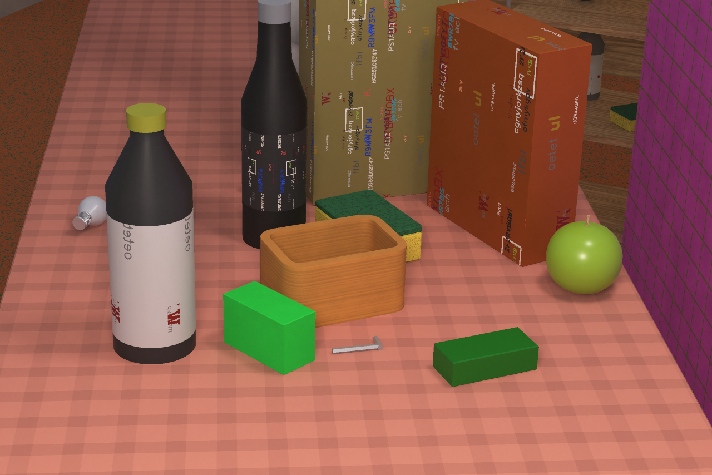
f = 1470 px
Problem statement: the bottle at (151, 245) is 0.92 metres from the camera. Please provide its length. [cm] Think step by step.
Distance = 92.0 cm (from the question)
Edge pixels: (144, 103), (156, 364)
Size in the image = √((156 − 144)² + (364 − 103)²) = 261 px
Physical size = distance × size in the image ÷ focal length = 92.0 × 261 ÷ 1470 = 16.3 cm
